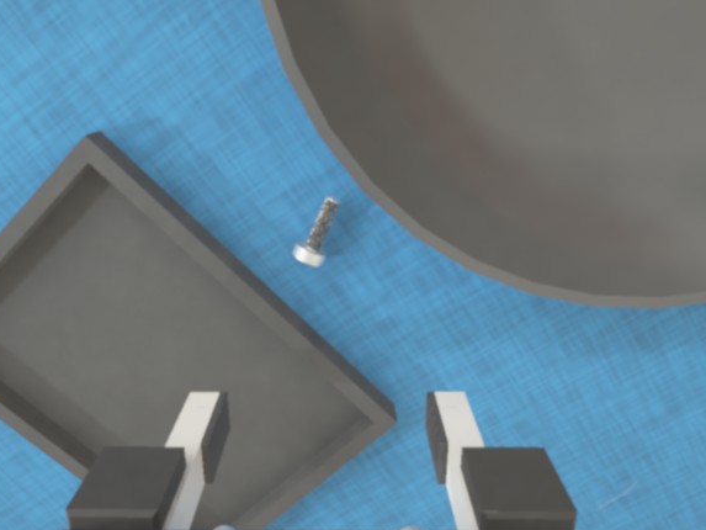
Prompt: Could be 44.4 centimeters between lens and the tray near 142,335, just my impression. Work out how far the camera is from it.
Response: ~18.1 centimeters.

